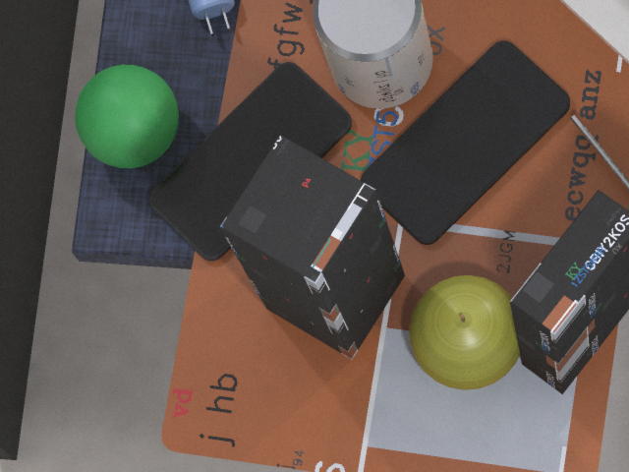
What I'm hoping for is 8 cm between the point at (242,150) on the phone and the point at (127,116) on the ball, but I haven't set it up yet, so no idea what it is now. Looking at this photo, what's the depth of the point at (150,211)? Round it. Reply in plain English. Relative to the camera, the point at (150,211) sits at a depth of 184 cm.
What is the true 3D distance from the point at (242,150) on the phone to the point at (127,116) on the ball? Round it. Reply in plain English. In the real scene, the point at (242,150) on the phone and the point at (127,116) on the ball are separated by 9 cm, point to point.
